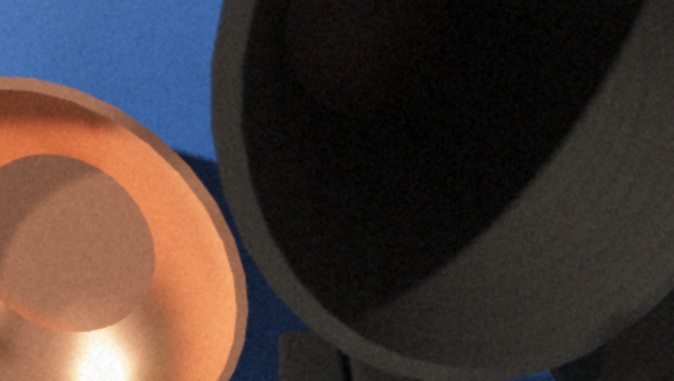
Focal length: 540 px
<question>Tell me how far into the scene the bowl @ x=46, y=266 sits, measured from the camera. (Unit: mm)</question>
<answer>The camera is separated from the bowl @ x=46, y=266 by 152mm.</answer>
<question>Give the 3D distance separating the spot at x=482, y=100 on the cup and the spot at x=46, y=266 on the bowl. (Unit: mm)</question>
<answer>Measured point to point, the spot at x=482, y=100 on the cup and the spot at x=46, y=266 on the bowl are 139mm apart.</answer>
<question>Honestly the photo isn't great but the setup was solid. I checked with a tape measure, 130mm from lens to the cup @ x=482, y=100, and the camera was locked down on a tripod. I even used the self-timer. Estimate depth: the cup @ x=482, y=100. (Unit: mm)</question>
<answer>The z-distance from the camera to the cup @ x=482, y=100 is 130mm.</answer>
